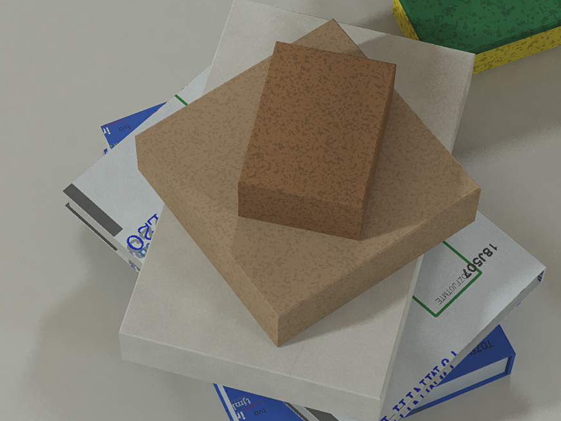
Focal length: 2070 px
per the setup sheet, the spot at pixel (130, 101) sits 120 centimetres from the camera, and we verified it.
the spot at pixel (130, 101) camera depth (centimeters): 120
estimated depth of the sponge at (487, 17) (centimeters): 119.6
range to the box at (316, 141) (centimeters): 101.5
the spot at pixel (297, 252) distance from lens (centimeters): 102.5
